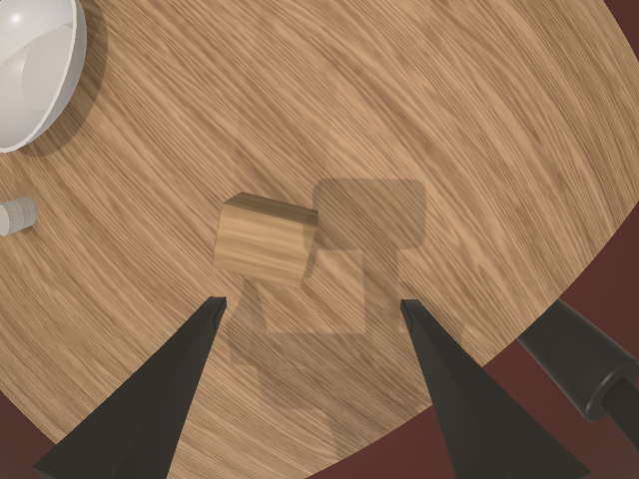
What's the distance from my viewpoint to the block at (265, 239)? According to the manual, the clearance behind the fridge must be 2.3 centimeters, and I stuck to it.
16 centimeters.
